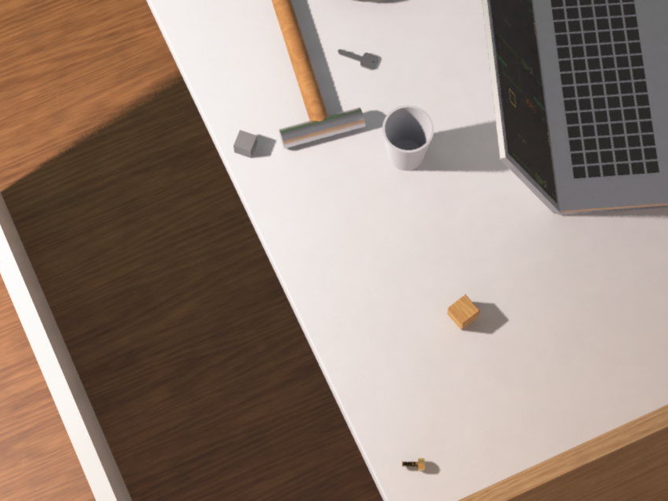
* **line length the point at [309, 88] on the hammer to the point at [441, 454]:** 0.5 metres
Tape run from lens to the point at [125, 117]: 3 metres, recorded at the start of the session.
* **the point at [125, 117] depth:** 3 metres
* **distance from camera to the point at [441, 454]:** 2.2 metres
